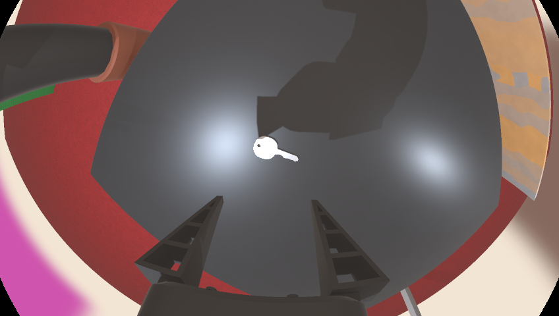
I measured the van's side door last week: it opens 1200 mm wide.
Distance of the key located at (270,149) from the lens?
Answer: It's roughly 221 mm from the lens.
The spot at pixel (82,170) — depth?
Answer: Close to 1010 mm.
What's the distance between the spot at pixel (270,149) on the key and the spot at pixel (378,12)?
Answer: Roughly 215 mm in a straight line.
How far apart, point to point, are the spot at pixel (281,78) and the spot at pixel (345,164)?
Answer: It's about 132 mm.
